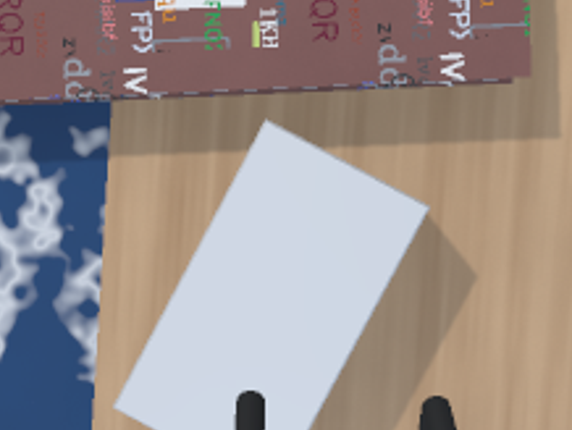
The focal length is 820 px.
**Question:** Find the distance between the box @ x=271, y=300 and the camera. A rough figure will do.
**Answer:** 10in

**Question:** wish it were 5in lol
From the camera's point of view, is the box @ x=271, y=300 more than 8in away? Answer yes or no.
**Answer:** Yes

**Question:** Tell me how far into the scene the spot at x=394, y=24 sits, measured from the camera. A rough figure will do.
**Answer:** 10in

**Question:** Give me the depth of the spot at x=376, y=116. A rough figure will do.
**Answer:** 11in

